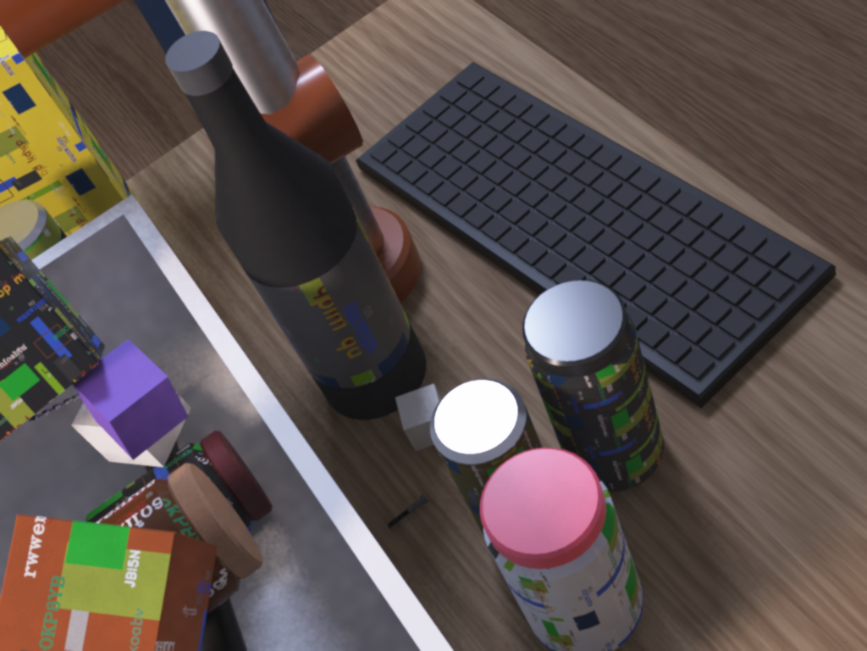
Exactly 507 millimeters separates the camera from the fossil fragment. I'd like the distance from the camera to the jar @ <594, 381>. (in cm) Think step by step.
True size: about 6.0 cm
Opposite edges: (542, 399), (646, 372)
Apparent size = sqrt((646 - 542)^2 + (399 - 372)^2) = 107 px
Focal length: about 1240 px
Depth = focal length * true size / apparent size = 1240 * 6.0 / 107 = 69.5 cm
